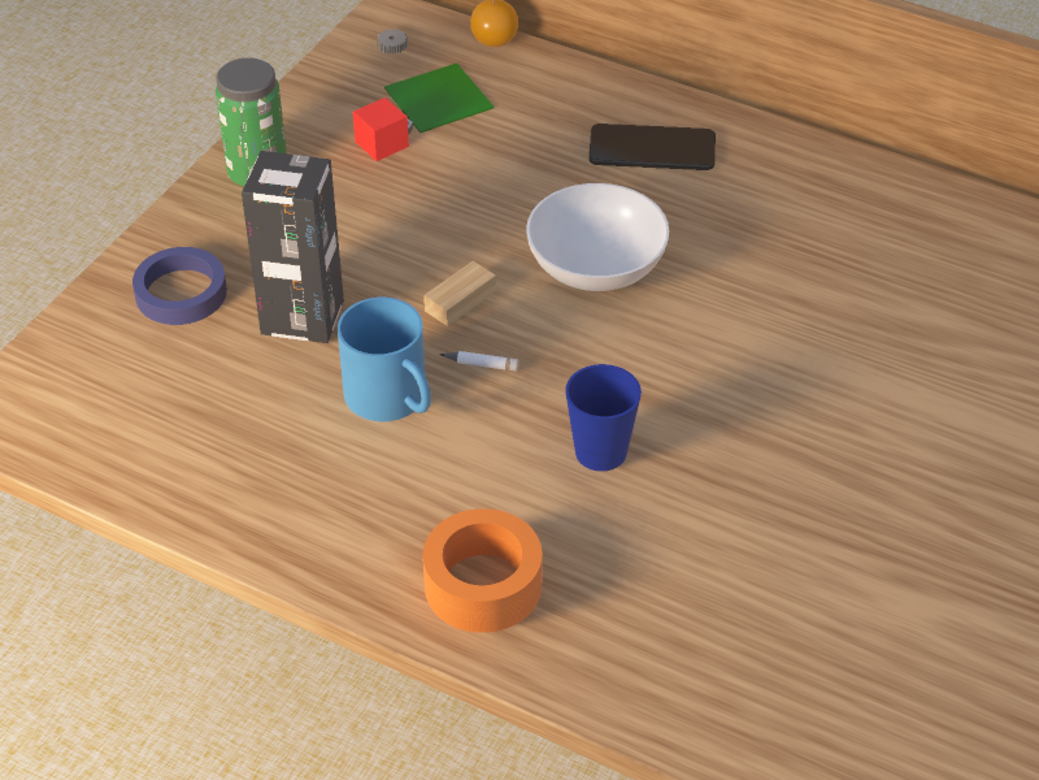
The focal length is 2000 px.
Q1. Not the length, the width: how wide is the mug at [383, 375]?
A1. 0.08 meters

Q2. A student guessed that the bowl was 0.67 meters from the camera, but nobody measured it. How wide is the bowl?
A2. 0.16 meters

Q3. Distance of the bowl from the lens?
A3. 2.27 meters

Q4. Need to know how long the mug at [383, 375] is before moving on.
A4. 0.13 meters

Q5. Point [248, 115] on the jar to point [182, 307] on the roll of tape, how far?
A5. 0.25 meters

